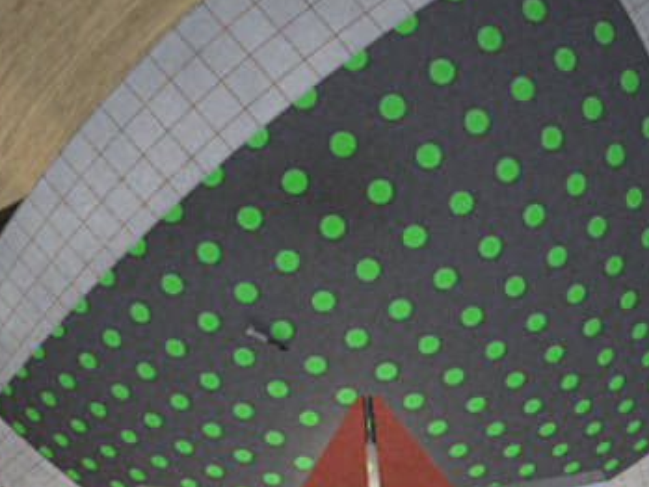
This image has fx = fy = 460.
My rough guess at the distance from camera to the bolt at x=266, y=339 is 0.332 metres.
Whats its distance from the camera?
0.246 metres

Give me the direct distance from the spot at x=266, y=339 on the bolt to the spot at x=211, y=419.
0.077 metres

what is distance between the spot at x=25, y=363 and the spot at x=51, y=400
0.033 metres

